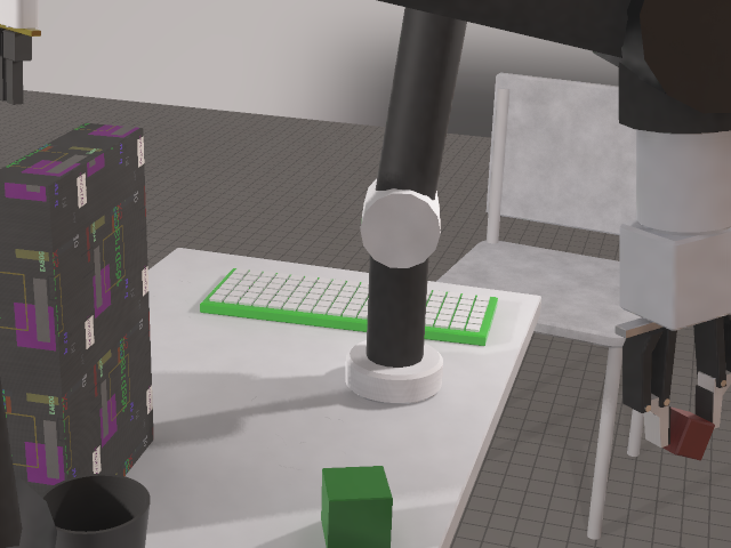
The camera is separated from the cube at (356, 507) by 39.4in.
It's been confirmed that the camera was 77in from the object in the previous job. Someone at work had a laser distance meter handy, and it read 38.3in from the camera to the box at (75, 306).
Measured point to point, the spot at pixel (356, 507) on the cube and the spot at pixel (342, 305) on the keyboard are 20.1in apart.
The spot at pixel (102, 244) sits 39.8in from the camera.
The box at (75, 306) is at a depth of 38.3in.
